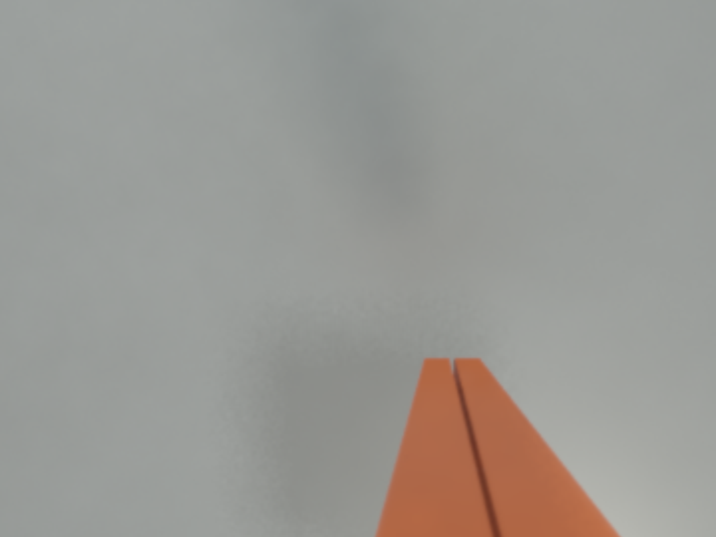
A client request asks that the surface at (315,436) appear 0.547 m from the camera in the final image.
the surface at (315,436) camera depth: 0.151 m.
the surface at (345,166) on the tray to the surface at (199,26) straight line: 0.032 m.
